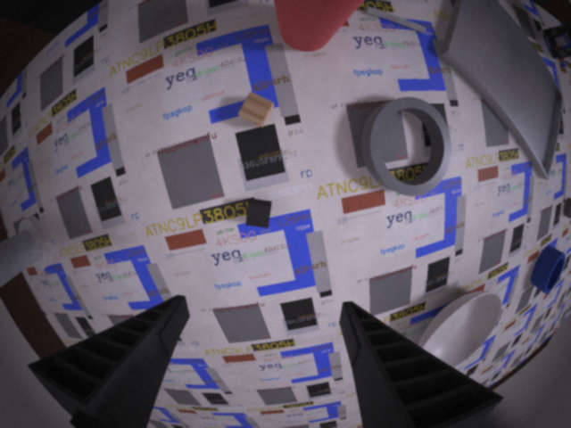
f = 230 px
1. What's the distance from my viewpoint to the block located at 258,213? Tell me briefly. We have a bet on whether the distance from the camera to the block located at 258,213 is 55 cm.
Roughly 21 cm from the viewpoint.
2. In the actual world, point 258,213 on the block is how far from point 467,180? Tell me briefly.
Just about 25.7 cm.
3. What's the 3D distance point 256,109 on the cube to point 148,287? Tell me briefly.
24.8 cm
